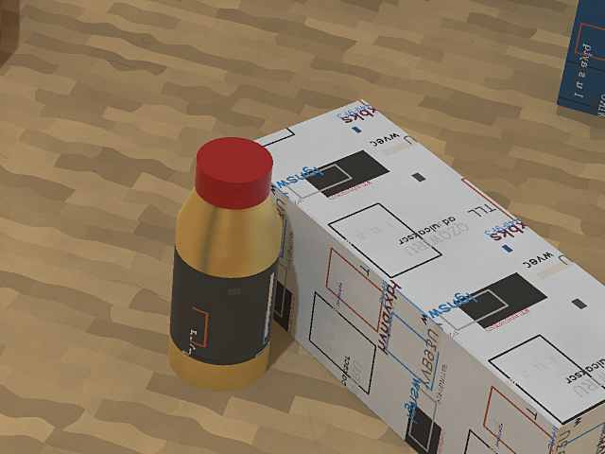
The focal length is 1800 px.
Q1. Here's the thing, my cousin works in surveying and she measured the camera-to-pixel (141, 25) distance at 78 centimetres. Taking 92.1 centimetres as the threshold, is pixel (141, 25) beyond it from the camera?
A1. no

